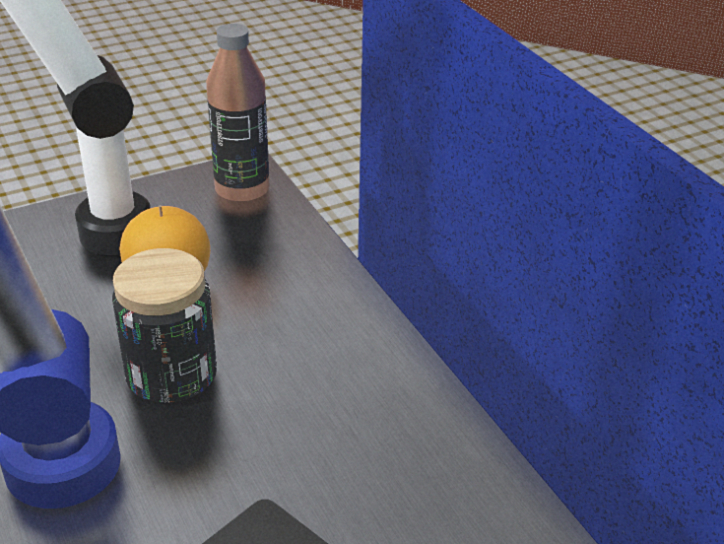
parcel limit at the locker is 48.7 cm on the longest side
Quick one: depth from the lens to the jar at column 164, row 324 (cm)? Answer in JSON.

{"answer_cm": 78.1}

